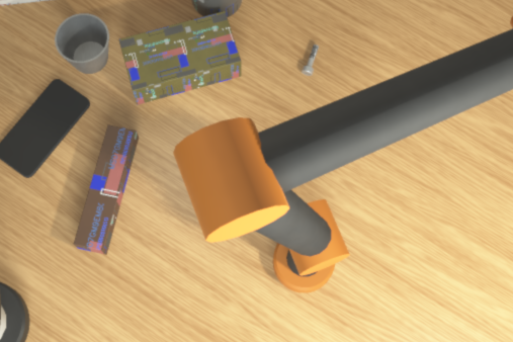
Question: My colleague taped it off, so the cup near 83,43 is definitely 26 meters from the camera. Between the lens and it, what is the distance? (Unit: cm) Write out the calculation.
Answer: 26 meters can't be right, so I'll go by the picture.
Actual span: about 8.9 cm
Endpoints: (56, 43), (108, 43)
Apparent span = 108 - 56 = 52 px
Focal length: about 840 px
Distance from the camera = focal length * actual span / apparent span = 840 * 8.9 / 52 = 143.8 cm
